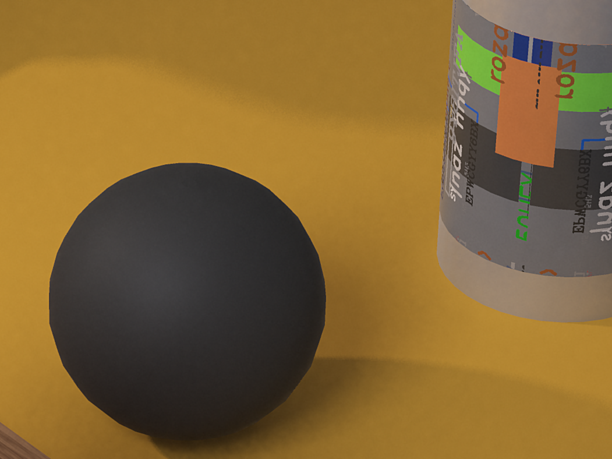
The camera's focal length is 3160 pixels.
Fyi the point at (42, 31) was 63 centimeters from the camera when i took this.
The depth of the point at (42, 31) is 63 centimeters.
